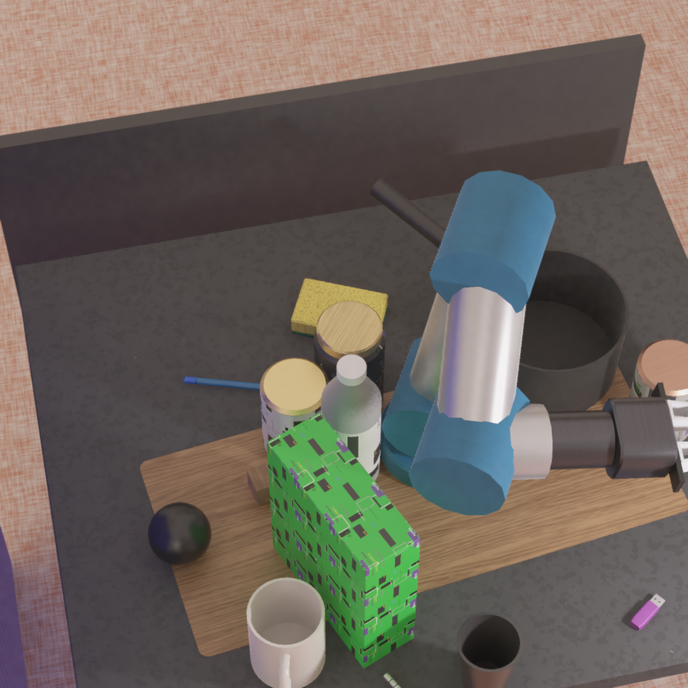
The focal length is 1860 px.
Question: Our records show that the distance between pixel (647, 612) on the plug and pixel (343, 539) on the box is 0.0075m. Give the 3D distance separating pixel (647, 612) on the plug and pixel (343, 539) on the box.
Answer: That 0.0075m doesn't fit this picture. I'd estimate 0.37m.

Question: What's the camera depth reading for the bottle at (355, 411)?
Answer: 1.9m

